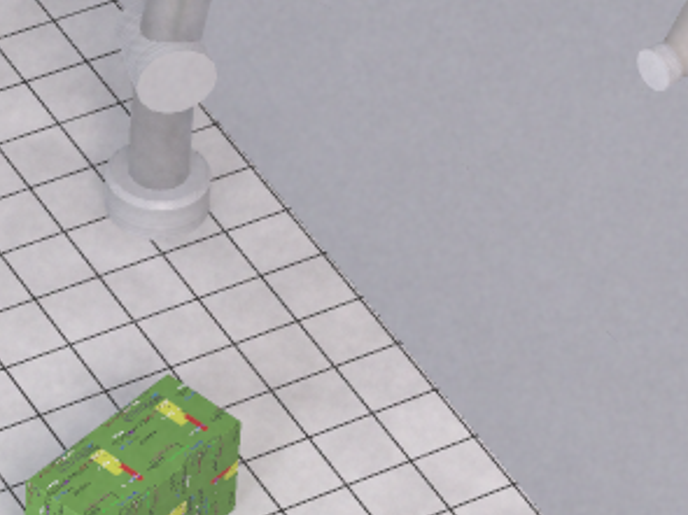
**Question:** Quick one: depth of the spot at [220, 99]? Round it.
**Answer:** 4.7 m.

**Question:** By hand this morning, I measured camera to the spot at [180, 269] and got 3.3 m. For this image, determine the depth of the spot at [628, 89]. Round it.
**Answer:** 4.8 m.

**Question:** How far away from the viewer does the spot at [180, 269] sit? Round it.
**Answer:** 3.3 m.

